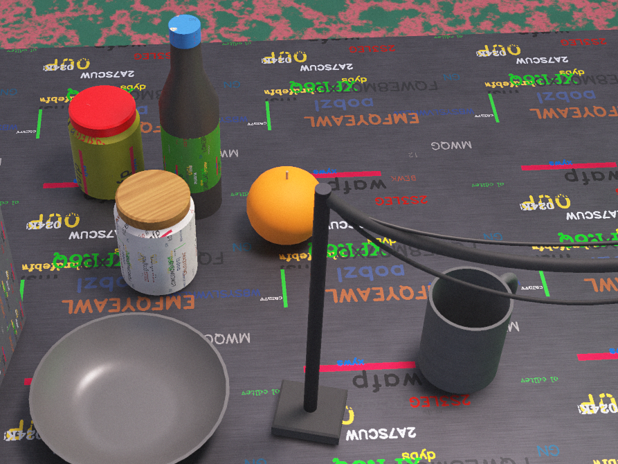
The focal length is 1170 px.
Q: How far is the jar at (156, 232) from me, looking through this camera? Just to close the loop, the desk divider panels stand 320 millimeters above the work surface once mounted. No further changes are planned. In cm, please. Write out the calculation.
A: True size ≈ 7.5 cm
Opposite edges: (117, 234), (195, 229)
Apparent size = √((195 − 117)² + (234 − 229)²) = 78 px
Depth = focal length × true size / apparent size = 1170 × 7.5 / 78 = 112.5 cm
